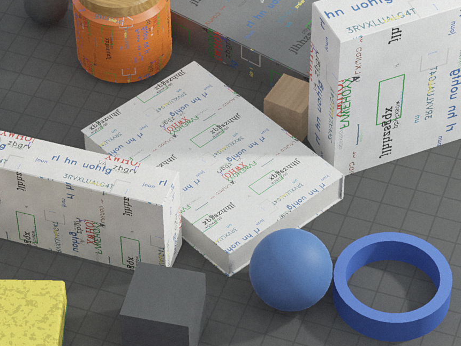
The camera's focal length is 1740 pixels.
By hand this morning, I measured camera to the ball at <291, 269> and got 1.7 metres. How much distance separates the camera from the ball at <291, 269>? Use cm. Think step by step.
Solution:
Depth ≈ 170.0 cm, as given
Answer: 170.0 cm
